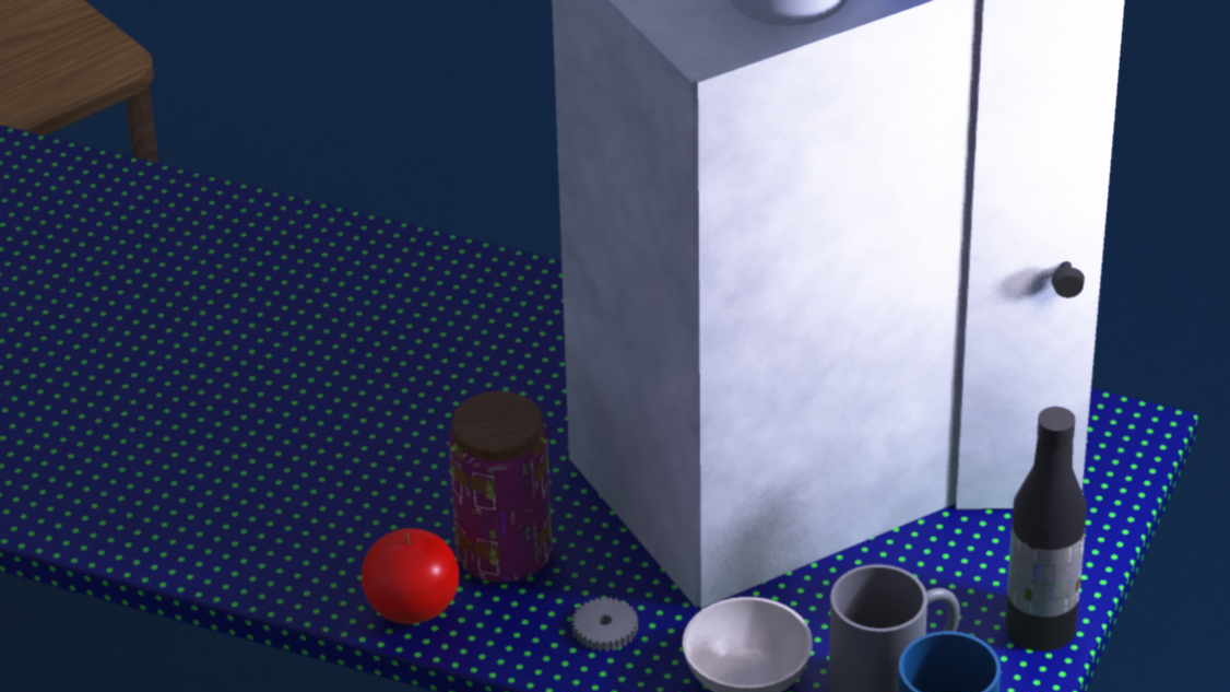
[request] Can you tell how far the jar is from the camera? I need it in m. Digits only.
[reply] 3.07
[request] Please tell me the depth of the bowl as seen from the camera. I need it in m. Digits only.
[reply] 3.08
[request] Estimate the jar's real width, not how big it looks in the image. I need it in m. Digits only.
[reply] 0.08
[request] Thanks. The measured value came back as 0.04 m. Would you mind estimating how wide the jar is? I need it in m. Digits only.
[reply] 0.04
